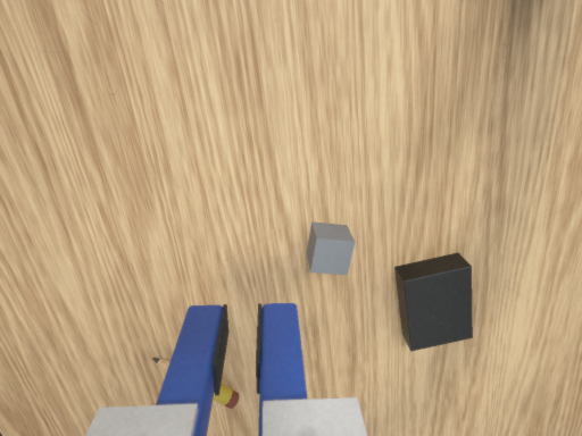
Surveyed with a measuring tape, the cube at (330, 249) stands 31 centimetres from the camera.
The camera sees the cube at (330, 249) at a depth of 31 centimetres.
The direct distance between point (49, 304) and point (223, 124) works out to 24 centimetres.
